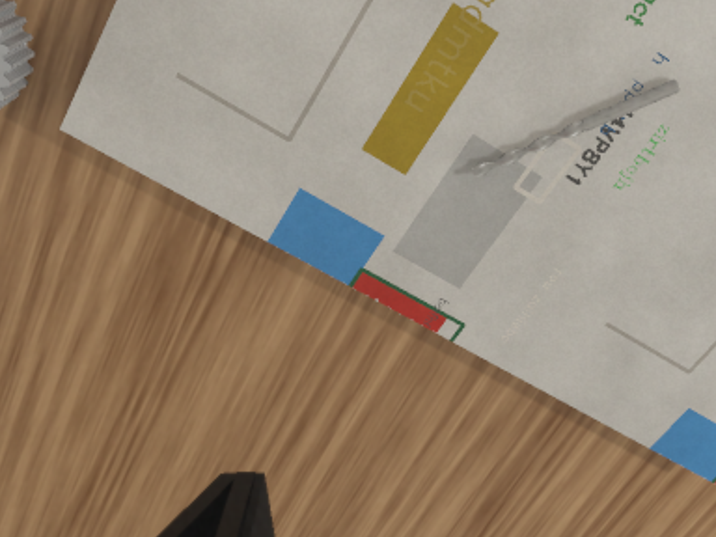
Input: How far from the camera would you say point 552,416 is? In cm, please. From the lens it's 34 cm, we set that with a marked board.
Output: 34
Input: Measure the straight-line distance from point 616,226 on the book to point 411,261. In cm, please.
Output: 7.3
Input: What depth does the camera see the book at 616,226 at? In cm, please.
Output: 28.6
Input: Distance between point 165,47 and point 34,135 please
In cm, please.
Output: 6.3
